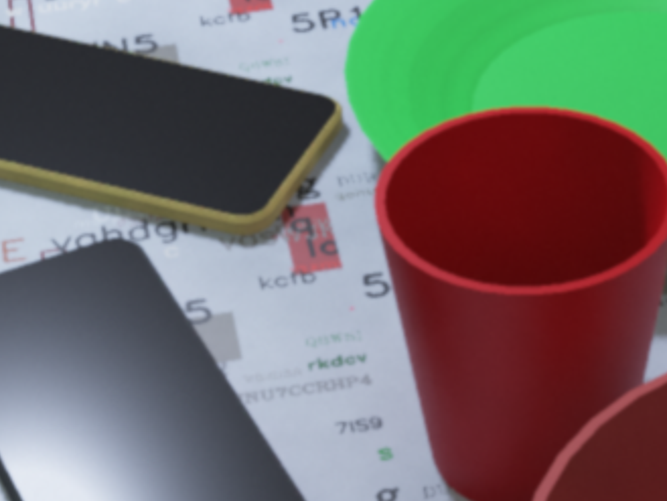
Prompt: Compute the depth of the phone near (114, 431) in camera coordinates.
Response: 818 mm

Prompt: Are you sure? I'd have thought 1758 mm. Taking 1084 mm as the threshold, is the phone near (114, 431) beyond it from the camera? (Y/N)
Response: N

